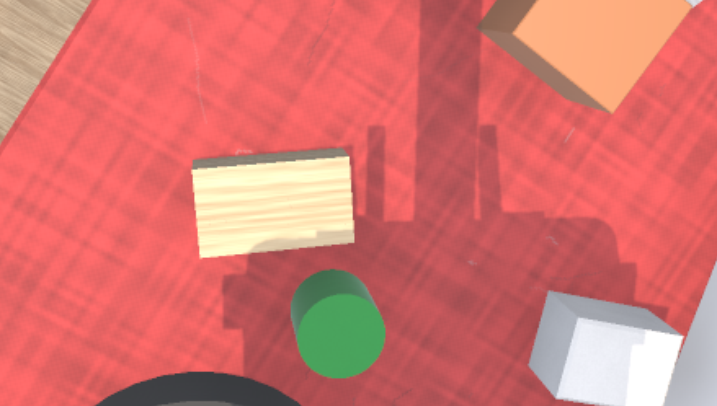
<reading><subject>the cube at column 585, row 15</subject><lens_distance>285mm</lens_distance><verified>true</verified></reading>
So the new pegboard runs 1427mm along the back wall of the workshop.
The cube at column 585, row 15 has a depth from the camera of 285mm.
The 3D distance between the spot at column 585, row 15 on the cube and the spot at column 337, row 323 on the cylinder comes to 123mm.
